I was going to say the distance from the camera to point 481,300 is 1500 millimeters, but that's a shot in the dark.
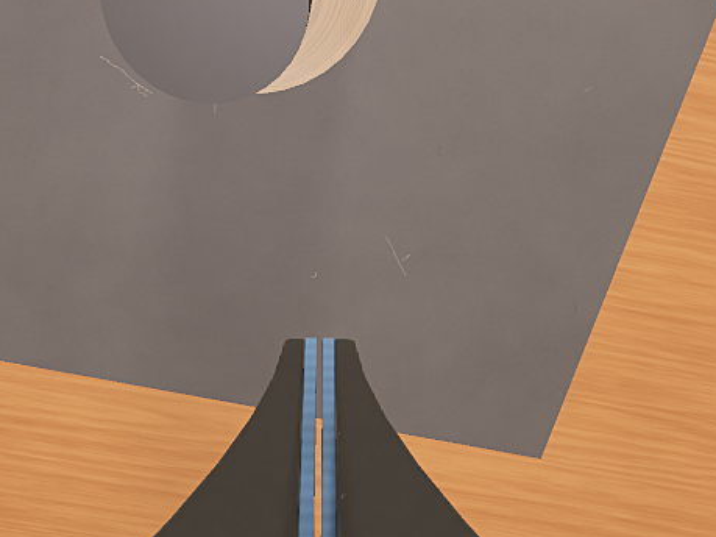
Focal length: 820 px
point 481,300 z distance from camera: 341 millimeters
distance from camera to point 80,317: 343 millimeters
